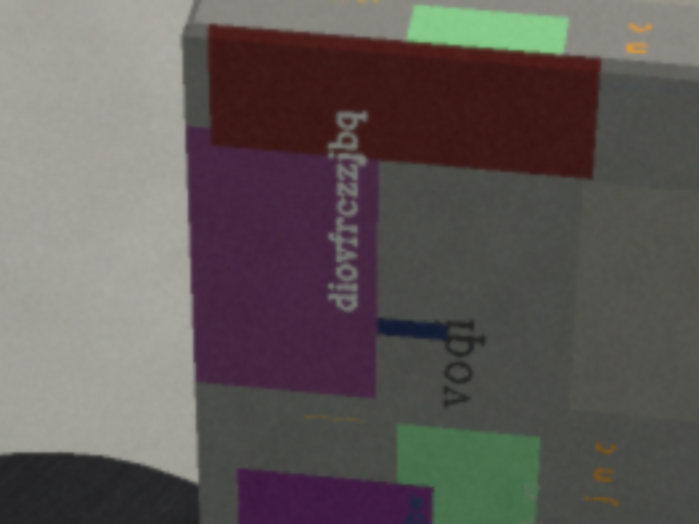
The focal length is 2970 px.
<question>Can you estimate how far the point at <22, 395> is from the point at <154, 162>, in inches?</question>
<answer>2.9 in.</answer>
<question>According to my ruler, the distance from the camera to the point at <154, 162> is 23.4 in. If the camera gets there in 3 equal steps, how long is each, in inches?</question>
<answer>7.8 in.</answer>
